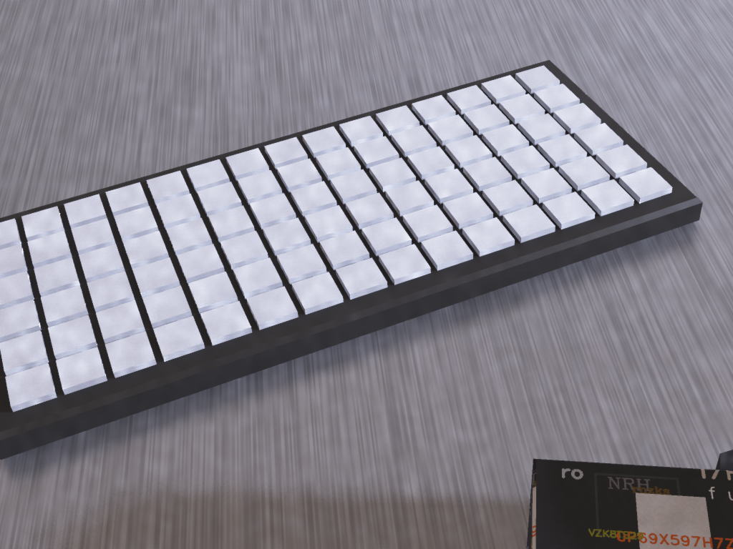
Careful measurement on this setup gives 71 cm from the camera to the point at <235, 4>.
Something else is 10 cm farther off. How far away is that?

81 cm

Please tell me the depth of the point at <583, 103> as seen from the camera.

55.8 cm

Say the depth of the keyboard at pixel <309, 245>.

48.6 cm

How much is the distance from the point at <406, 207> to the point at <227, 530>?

18.7 cm

